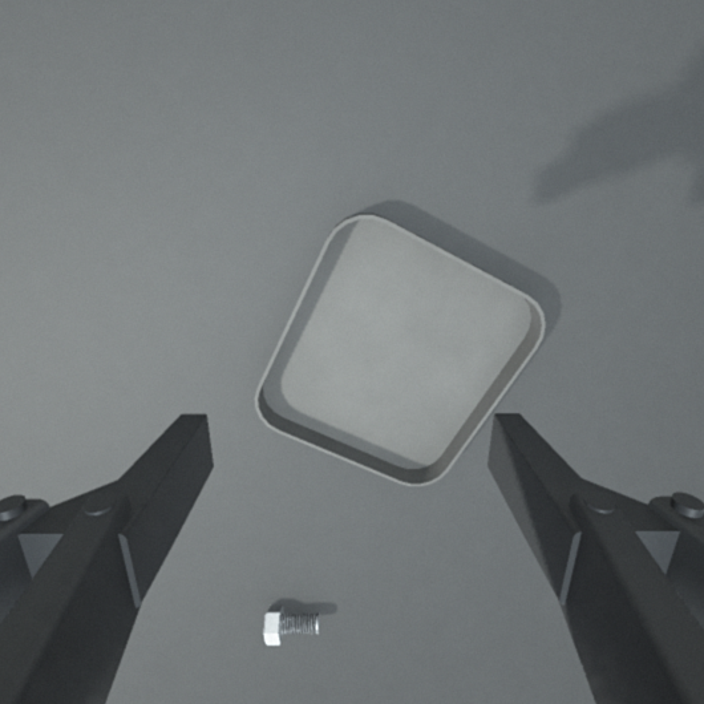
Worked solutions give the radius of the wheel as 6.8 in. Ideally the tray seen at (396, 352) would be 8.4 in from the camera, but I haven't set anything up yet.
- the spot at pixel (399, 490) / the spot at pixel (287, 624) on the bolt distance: 6.3 in
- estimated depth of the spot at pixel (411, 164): 9.1 in
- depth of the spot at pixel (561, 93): 8.5 in
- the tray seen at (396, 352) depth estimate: 10.7 in
